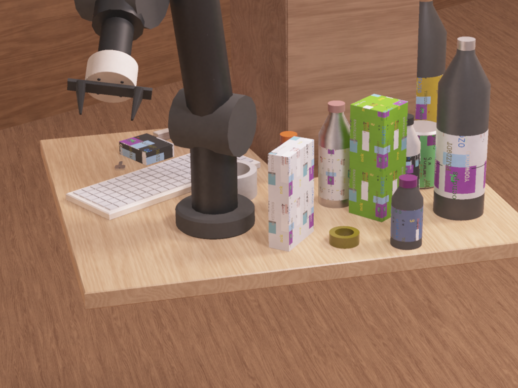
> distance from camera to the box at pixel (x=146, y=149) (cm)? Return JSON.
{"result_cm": 262}
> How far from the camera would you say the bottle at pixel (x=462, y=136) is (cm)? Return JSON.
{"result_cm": 229}
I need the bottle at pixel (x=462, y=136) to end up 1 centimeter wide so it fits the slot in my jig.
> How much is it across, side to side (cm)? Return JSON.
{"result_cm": 9}
